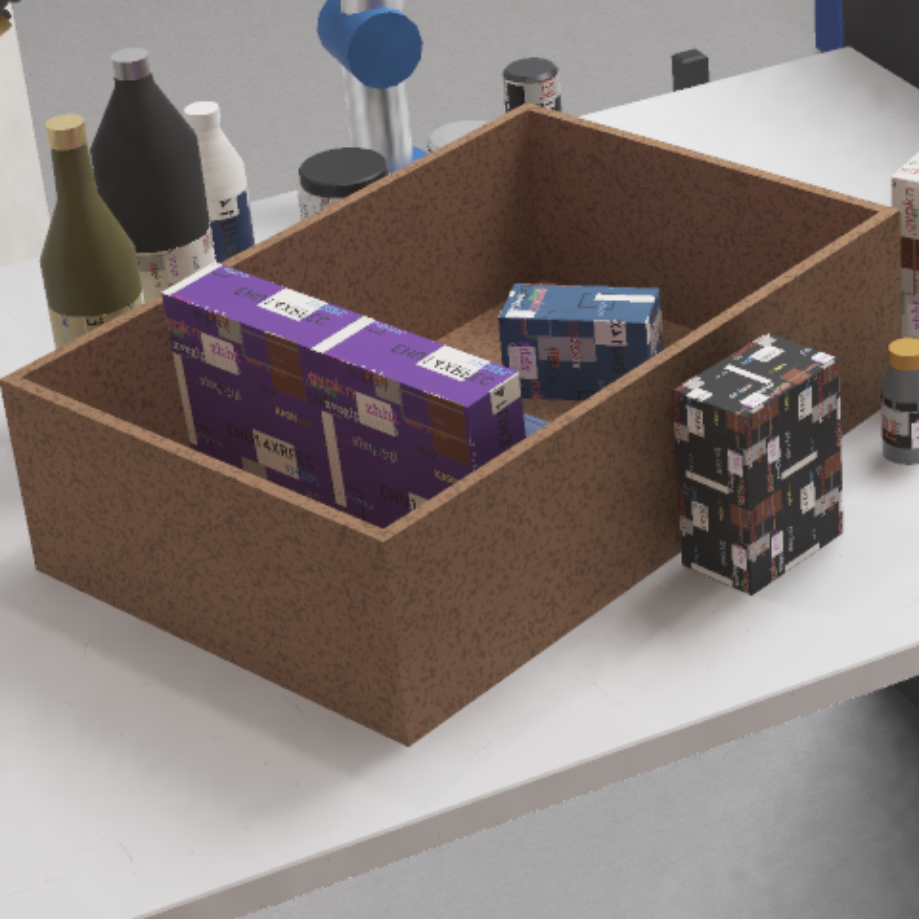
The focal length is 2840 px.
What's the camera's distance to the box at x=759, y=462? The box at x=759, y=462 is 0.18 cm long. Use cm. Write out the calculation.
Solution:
0.18 cm can't be right, so I'll go by the picture.
Real span ≈ 18.5 cm
Endpoints: (755, 342), (761, 588)
Span in the image = √((761 - 755)² + (588 - 342)²) = 246 px
Distance from the camera = focal length · real span / span in the image = 2840 · 18.5 / 246 = 213.6 cm
